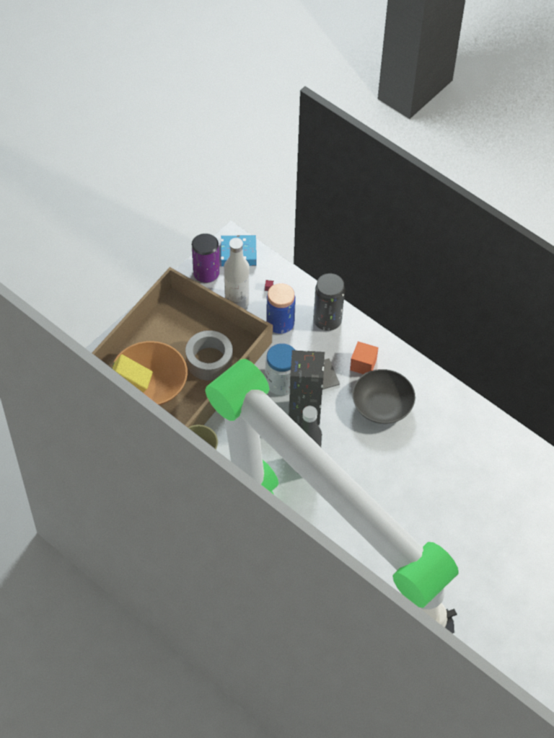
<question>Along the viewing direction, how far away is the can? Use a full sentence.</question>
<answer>The range from the camera to the can is 11.6ft.</answer>
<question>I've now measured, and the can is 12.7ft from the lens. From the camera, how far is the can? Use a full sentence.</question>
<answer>In camera coordinates, the can has a depth of 12.7ft.</answer>
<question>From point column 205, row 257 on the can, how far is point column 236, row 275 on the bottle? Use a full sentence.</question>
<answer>The straight-line distance between point column 205, row 257 on the can and point column 236, row 275 on the bottle is 0.4ft.</answer>
